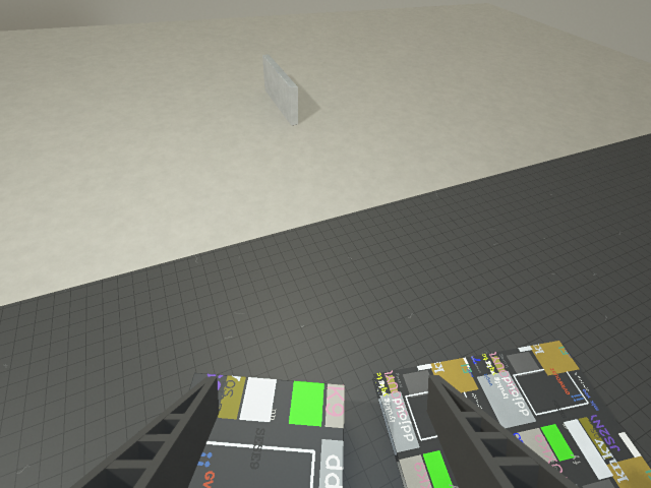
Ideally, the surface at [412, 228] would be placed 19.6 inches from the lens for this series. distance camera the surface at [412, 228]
19.2 inches

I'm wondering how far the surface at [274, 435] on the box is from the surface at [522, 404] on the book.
9 inches

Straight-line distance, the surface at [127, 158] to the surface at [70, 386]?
76.8 inches

